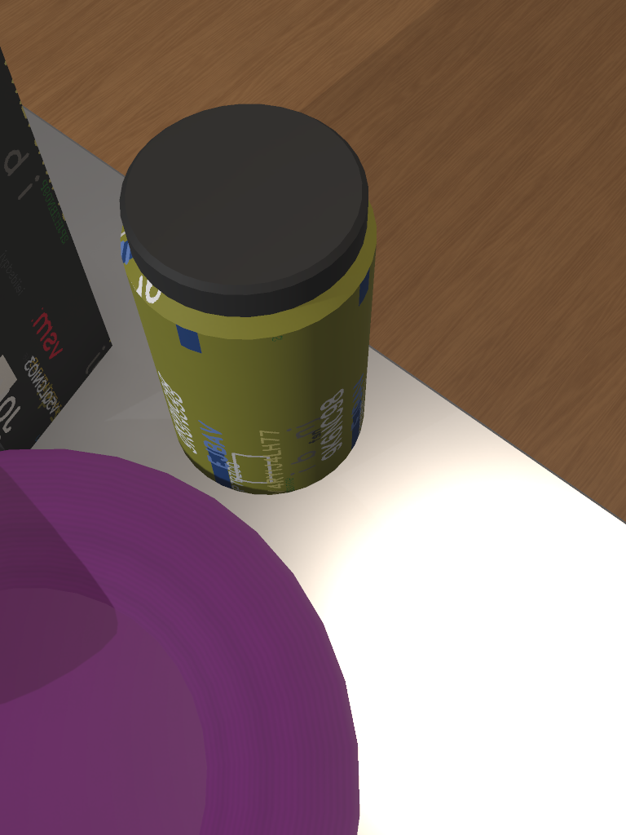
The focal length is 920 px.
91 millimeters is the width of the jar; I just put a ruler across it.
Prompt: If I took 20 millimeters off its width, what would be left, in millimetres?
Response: 71

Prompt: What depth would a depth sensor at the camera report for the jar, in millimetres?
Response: 311

